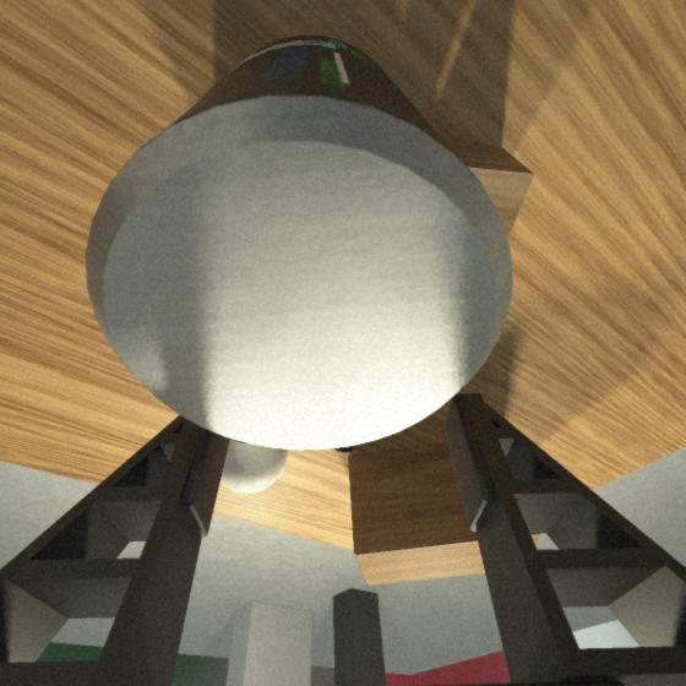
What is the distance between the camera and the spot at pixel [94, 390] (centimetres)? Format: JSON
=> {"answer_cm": 23.3}
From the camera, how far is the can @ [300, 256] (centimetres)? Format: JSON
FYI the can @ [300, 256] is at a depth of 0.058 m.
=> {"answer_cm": 5.8}
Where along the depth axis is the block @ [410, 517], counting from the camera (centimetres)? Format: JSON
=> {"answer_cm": 25}
